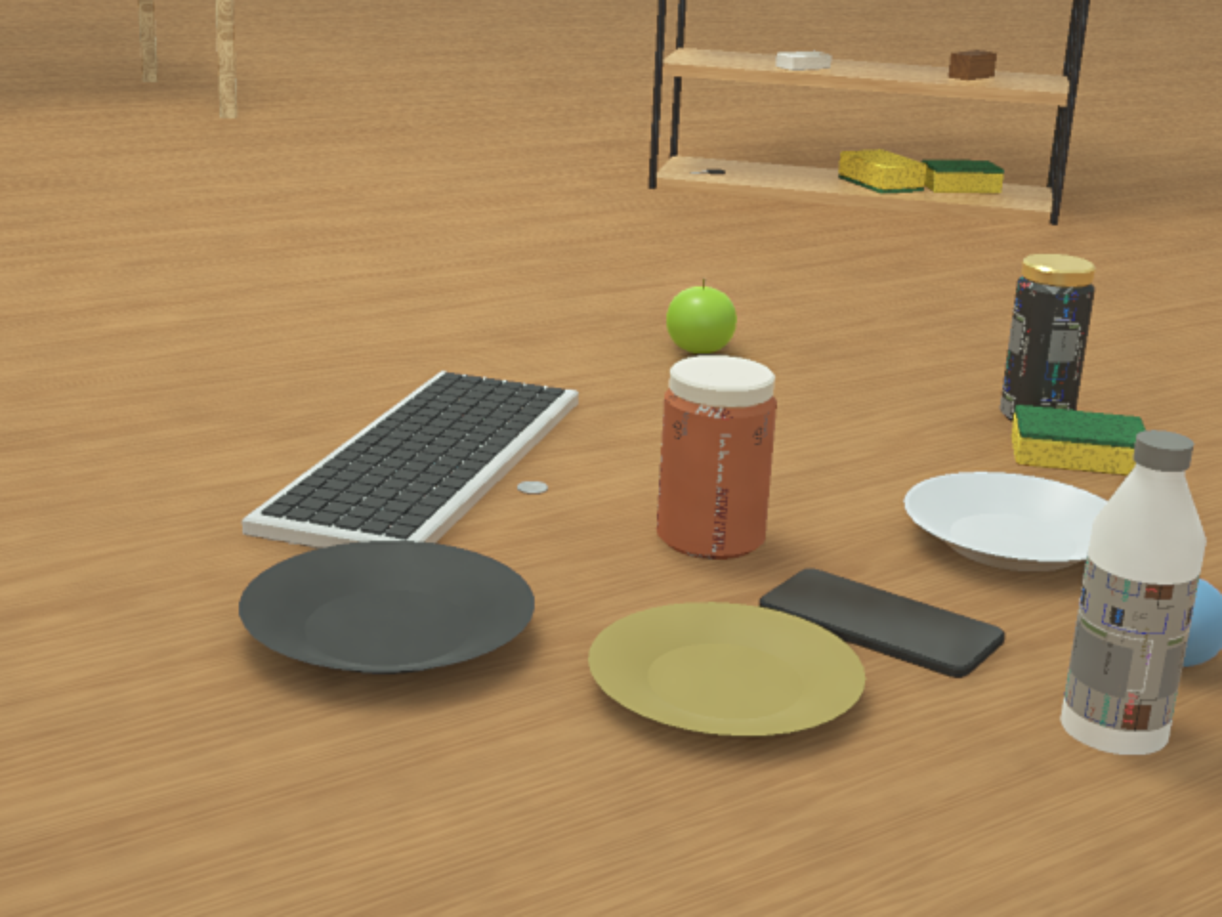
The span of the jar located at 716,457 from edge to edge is 75 millimetres.
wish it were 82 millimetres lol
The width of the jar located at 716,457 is 75 millimetres.
